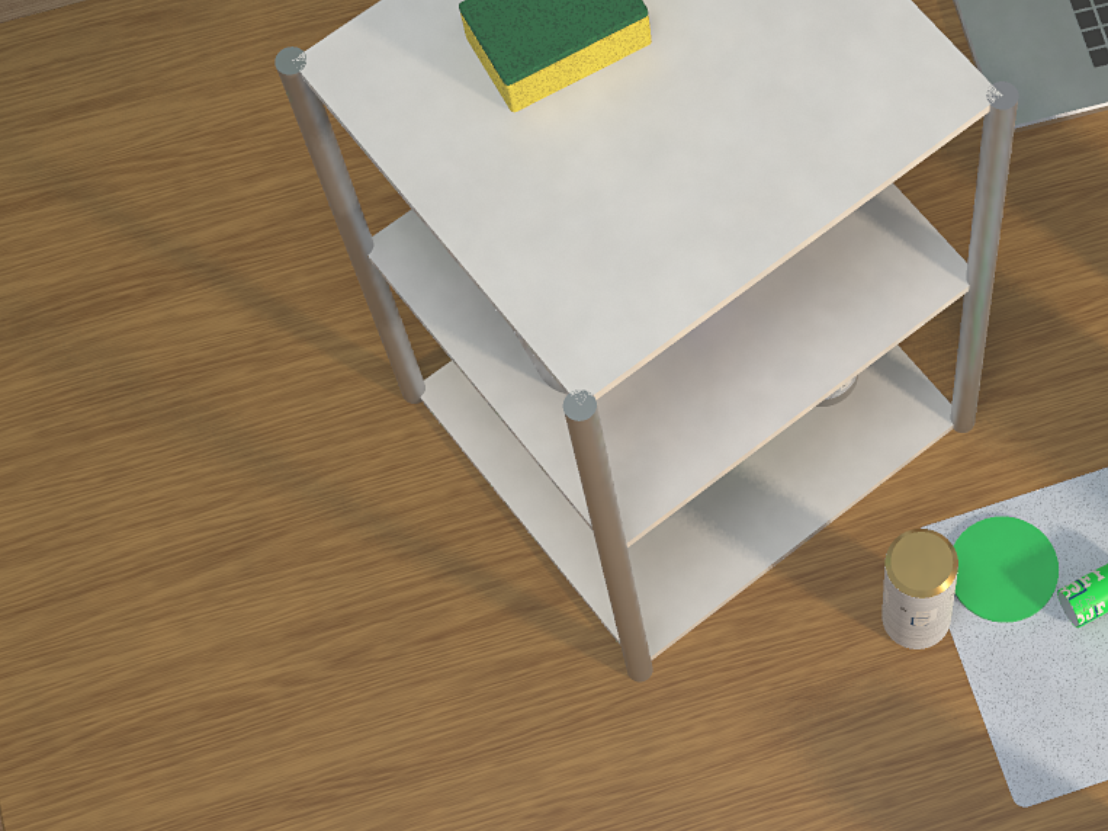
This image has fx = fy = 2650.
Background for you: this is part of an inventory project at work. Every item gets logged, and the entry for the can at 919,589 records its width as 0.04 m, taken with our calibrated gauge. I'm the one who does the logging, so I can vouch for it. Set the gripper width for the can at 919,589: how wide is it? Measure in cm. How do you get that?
Actual size ≈ 4.0 cm (your figure)
So the width is 4.0 cm.
